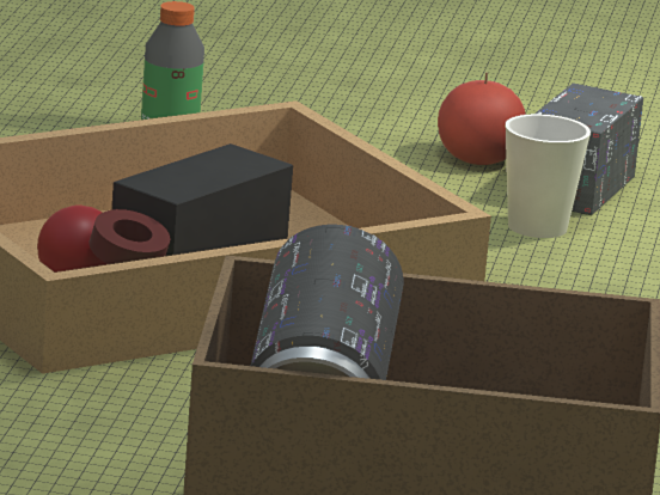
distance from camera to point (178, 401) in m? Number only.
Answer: 2.68
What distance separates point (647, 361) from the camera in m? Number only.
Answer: 2.43
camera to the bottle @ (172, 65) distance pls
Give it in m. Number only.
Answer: 3.19
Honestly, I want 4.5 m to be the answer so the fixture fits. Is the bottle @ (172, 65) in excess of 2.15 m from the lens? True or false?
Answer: True.
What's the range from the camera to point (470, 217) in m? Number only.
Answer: 2.88
